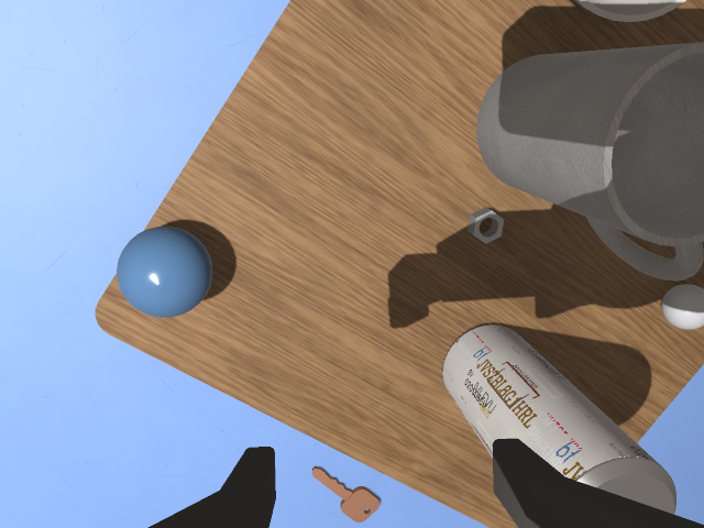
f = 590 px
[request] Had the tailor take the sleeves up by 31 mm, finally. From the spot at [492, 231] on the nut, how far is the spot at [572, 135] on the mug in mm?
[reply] About 106 mm
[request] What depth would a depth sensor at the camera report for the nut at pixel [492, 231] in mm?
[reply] About 319 mm
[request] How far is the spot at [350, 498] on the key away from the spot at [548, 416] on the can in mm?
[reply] About 157 mm
